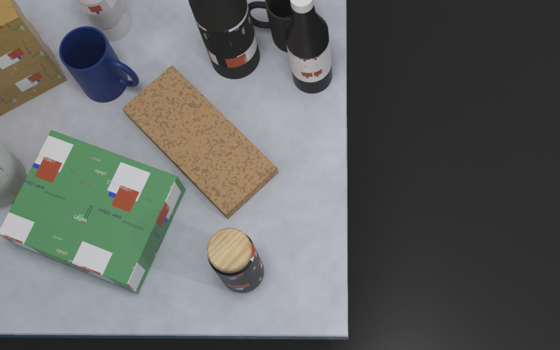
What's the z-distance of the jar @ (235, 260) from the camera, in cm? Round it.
110 centimetres
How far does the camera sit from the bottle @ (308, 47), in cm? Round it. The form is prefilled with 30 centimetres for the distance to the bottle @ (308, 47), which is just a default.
118 centimetres
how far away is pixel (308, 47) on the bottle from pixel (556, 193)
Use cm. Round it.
94 centimetres
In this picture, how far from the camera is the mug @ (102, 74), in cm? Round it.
127 centimetres
